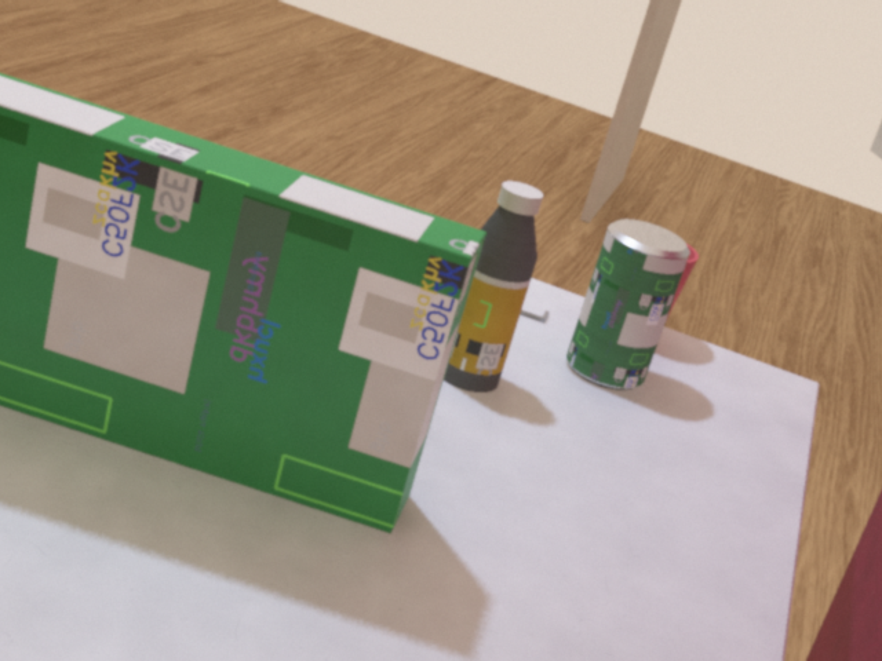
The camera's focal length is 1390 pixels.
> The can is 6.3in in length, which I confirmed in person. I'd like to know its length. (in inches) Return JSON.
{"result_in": 6.3}
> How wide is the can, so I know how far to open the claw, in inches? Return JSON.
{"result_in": 3.1}
